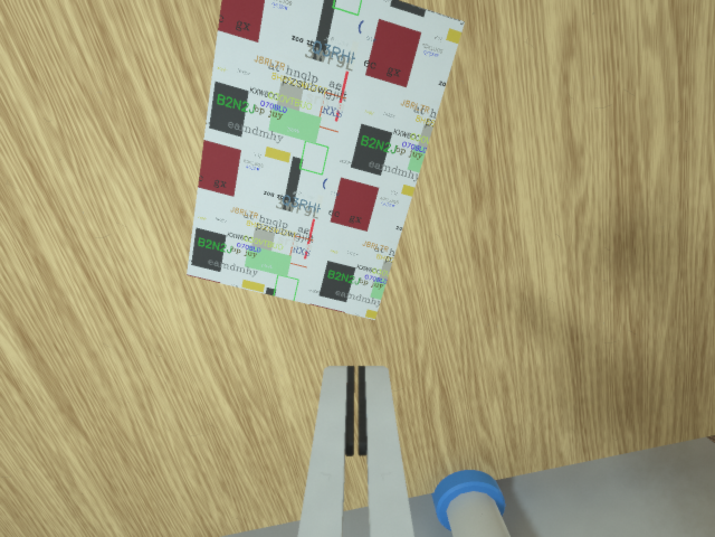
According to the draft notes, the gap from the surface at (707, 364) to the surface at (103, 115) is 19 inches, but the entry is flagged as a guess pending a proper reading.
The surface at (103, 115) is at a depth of 12 inches.
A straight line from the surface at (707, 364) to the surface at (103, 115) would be 28 inches long.
